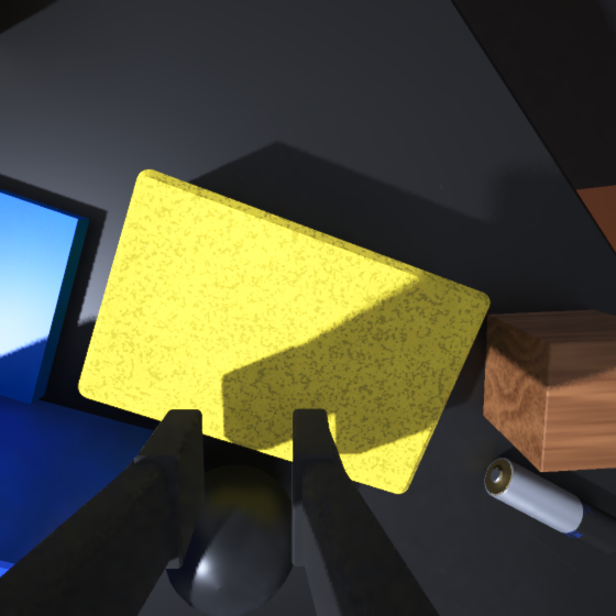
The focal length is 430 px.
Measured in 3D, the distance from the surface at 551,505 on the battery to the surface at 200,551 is 11.9 centimetres.
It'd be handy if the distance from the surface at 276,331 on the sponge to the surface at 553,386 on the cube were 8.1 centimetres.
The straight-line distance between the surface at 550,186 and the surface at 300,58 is 9.1 centimetres.
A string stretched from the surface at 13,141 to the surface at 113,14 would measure 4.9 centimetres.
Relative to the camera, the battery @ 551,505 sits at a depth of 15.1 centimetres.
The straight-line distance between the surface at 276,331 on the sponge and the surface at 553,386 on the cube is 7.6 centimetres.
